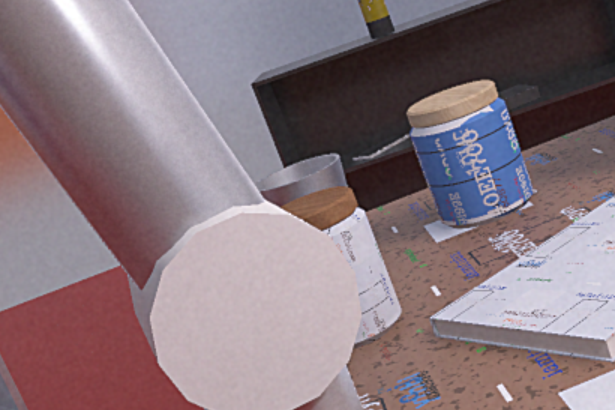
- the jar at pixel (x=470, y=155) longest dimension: 12 centimeters
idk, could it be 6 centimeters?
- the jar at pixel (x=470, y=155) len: 12 centimeters
